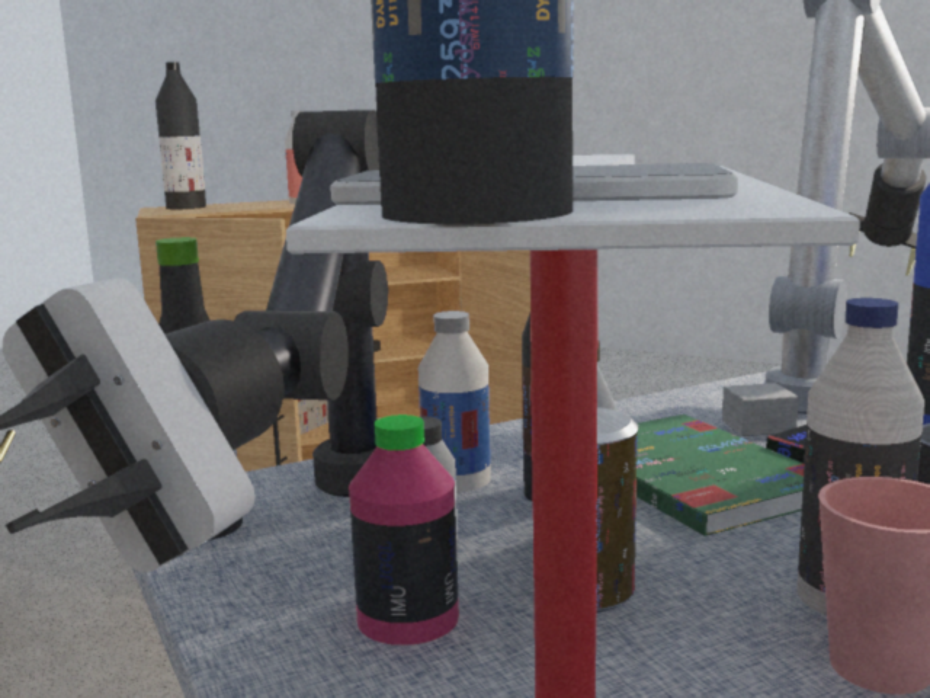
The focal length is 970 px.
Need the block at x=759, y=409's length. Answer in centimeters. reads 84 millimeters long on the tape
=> 8.4cm
